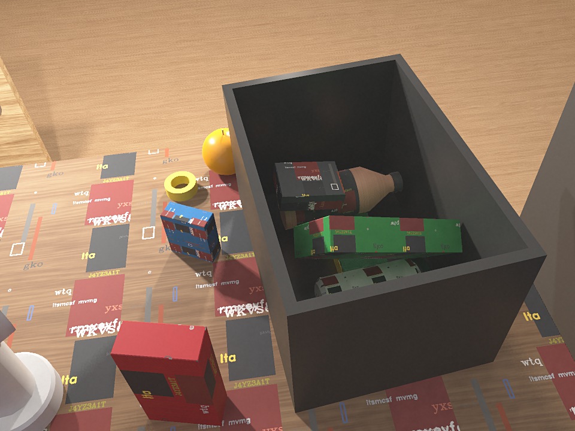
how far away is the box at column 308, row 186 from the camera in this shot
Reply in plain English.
Its depth is about 711 millimetres.
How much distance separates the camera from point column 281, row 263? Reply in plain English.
Roughly 530 millimetres.
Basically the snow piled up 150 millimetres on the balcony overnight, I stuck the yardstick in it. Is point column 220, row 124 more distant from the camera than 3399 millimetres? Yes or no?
no
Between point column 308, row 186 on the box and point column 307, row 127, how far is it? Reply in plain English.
Around 140 millimetres, point to point.
